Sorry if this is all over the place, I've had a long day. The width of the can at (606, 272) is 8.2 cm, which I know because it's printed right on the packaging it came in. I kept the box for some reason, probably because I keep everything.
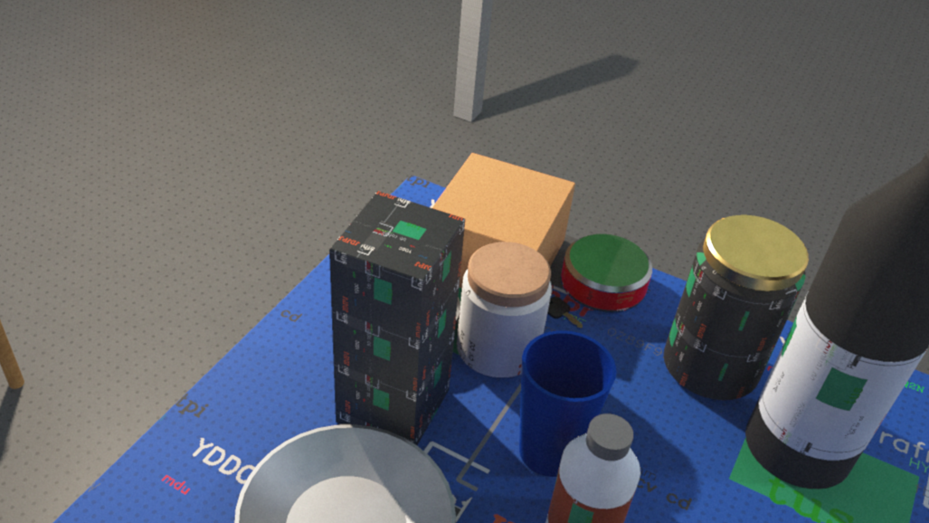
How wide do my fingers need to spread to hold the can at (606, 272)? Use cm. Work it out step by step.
Physical size = 8.2 cm, as given
Answer: 8.2 cm
